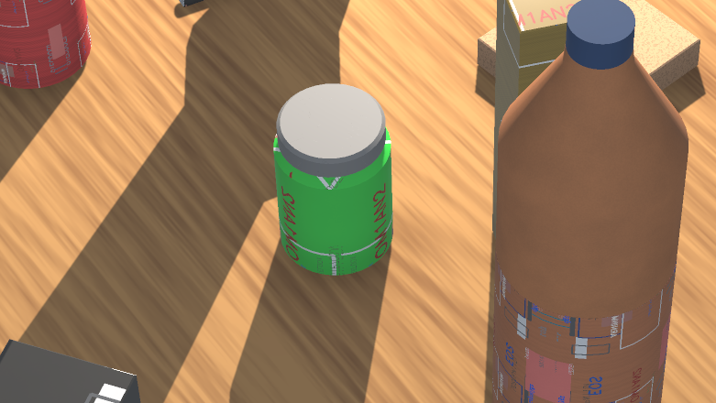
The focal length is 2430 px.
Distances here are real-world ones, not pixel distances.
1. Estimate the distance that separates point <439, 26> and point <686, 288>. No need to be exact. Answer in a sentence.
A string stretched from point <439, 26> to point <686, 288> would measure 25 cm.
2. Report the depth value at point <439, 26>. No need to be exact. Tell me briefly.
The camera depth at point <439, 26> is 151 cm.
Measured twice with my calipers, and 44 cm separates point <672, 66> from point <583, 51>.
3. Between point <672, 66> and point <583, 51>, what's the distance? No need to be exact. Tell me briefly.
Point <672, 66> and point <583, 51> are 44 cm apart.
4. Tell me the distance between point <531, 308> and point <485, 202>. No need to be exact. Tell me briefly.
As the crow flies, point <531, 308> to point <485, 202> is 27 cm.
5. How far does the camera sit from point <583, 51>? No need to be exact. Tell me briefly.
The distance from the camera to point <583, 51> is 117 cm.
